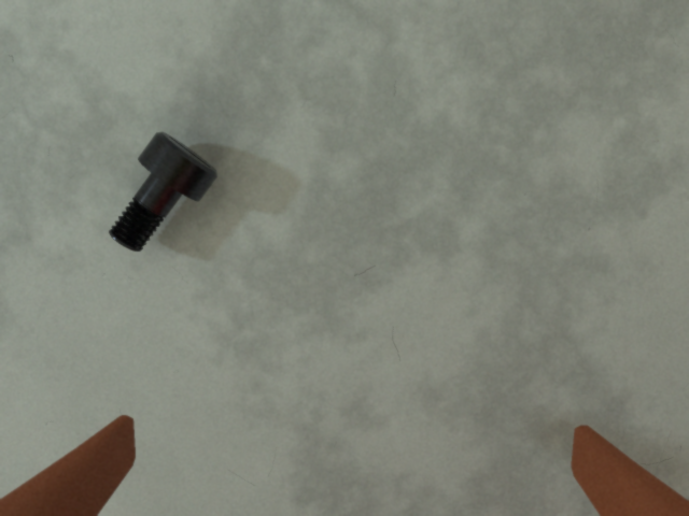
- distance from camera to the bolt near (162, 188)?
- 0.162 m
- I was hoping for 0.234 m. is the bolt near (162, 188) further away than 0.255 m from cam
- No
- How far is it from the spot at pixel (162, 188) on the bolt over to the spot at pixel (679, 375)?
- 0.197 m
